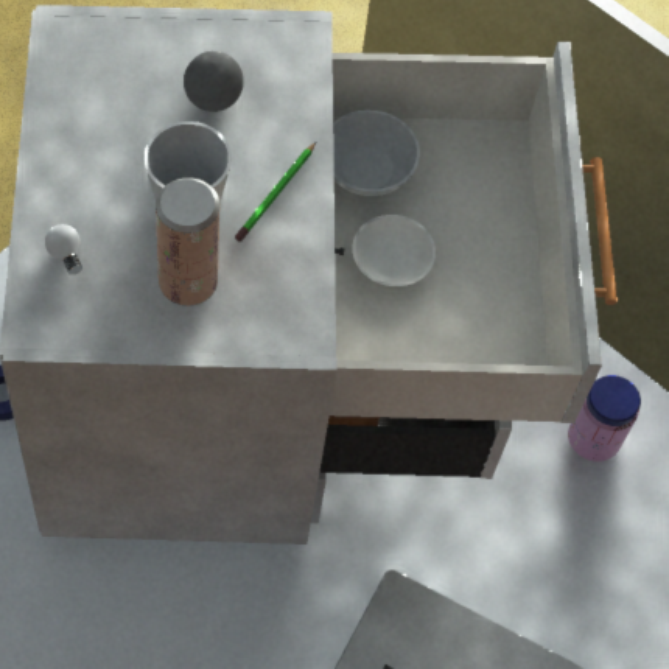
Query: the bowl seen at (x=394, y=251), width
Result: approximately 0.08 metres
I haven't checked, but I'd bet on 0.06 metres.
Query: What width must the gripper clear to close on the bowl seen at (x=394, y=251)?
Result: approximately 0.08 metres
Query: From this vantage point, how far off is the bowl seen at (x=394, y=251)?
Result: approximately 1.65 metres
